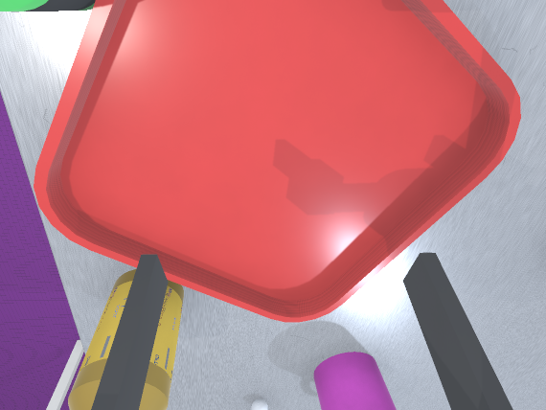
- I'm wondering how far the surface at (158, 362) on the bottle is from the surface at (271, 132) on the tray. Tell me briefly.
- They're about 18.9 centimeters apart.
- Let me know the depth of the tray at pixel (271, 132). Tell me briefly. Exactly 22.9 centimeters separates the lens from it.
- That's 22.9 centimeters.
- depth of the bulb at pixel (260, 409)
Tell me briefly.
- The camera is 41.9 centimeters from the bulb at pixel (260, 409).
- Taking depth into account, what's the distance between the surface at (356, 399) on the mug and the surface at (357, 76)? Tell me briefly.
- Straight line: 34 centimeters.
